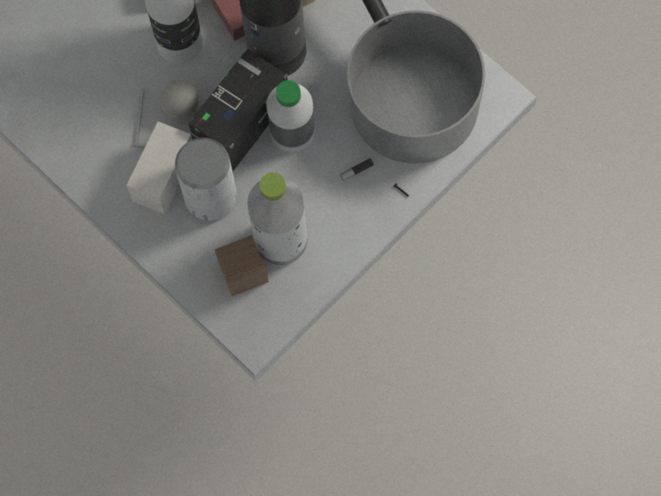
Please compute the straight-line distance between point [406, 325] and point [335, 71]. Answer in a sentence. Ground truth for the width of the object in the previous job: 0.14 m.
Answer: Measured in 3D, the distance from point [406, 325] to point [335, 71] is 0.8 m.
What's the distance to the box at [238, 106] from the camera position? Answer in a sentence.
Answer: The distance between the lens and the box at [238, 106] is 2.19 m.
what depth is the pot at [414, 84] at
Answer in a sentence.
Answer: Along the camera's viewing axis, the pot at [414, 84] is 2.27 m out.
